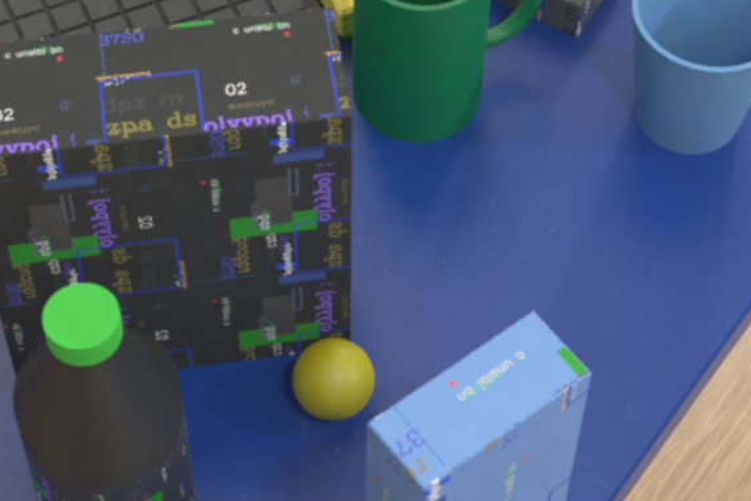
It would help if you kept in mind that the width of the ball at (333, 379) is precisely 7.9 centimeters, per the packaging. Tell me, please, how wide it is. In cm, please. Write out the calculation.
True size = 7.9 cm (as stated)
No estimate is needed, so the answer is 7.9 cm.
